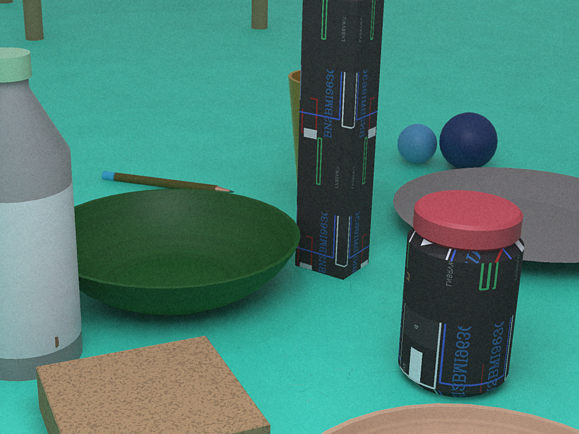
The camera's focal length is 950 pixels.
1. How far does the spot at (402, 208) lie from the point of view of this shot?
Approx. 79.1 centimeters.
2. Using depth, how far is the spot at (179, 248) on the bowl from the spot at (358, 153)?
Approx. 15.9 centimeters.
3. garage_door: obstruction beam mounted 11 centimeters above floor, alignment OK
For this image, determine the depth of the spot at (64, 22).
Approx. 164.7 centimeters.
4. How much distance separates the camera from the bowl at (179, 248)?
Approx. 72.7 centimeters.
